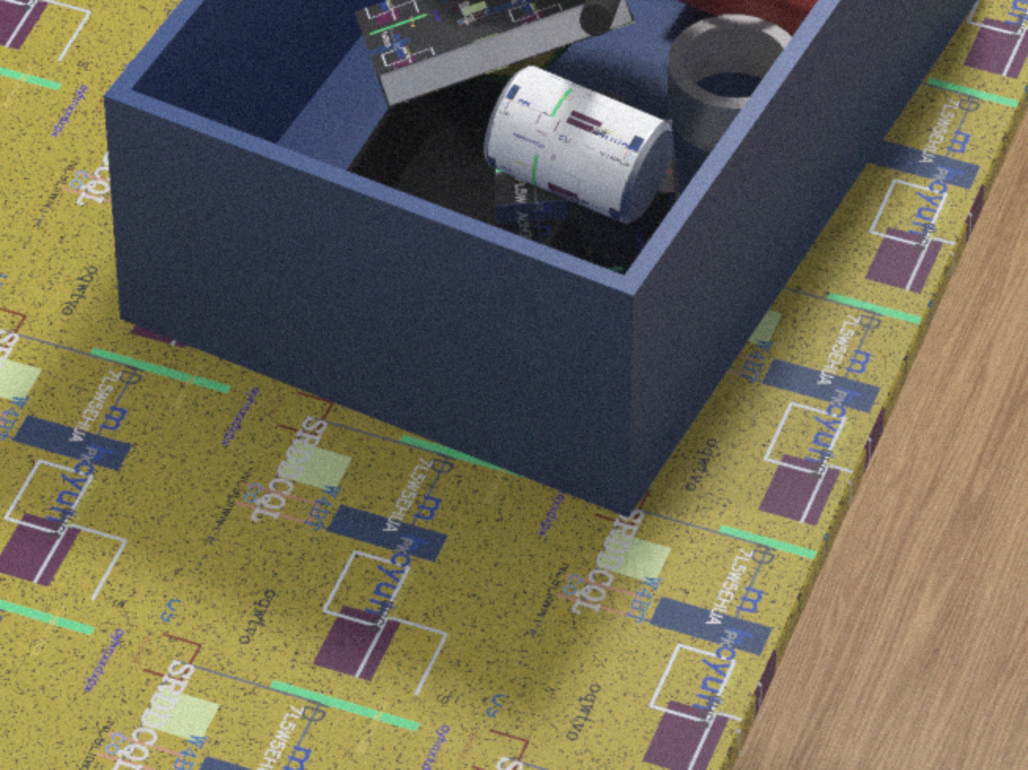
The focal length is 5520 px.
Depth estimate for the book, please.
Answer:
About 3.85 m.
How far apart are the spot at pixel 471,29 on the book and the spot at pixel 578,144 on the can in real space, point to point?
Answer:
About 0.18 m.
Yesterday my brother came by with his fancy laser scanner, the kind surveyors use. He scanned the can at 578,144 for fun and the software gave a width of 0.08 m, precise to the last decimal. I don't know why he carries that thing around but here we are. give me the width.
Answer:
0.08 m.
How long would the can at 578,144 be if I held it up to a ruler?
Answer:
About 0.13 m.
